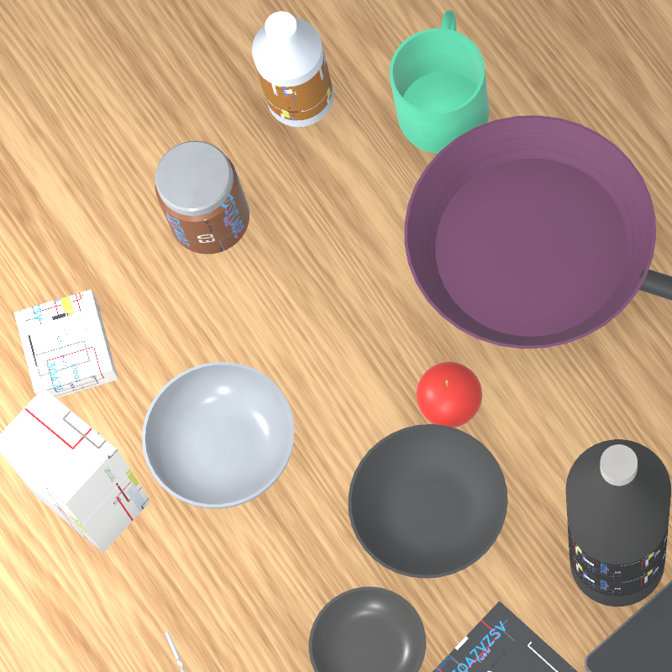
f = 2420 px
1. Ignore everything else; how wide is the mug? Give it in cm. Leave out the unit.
10
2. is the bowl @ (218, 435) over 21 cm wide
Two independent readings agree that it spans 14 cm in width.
no
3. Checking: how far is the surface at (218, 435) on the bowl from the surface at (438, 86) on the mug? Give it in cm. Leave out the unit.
41
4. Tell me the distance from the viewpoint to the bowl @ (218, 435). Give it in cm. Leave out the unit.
227
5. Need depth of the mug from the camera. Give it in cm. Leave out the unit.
239
